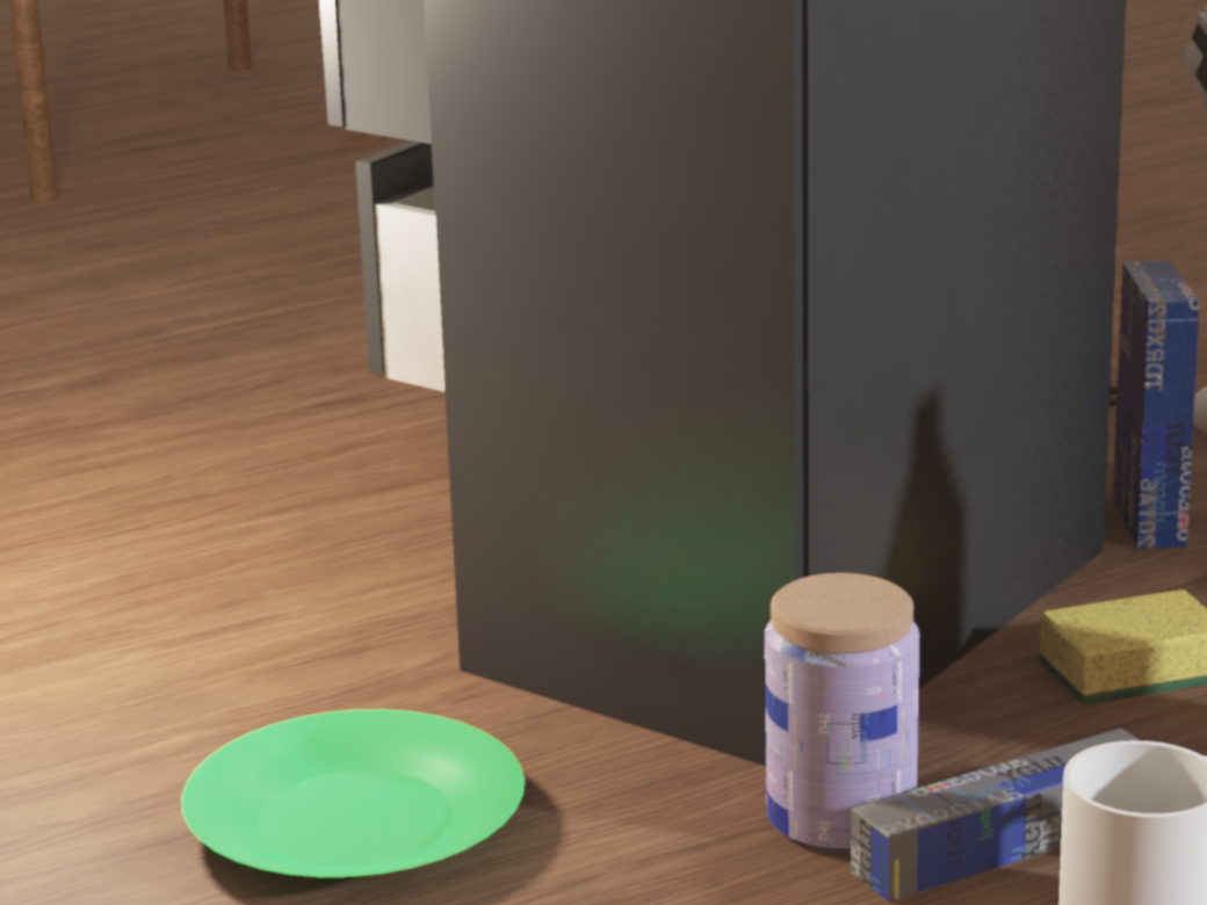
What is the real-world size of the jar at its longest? The span of the jar along its longest direction is 0.16 m.
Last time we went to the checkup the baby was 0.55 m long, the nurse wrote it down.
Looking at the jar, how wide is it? The width of the jar is 0.09 m.
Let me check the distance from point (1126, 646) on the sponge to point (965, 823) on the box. Point (1126, 646) on the sponge and point (965, 823) on the box are 0.25 m apart.
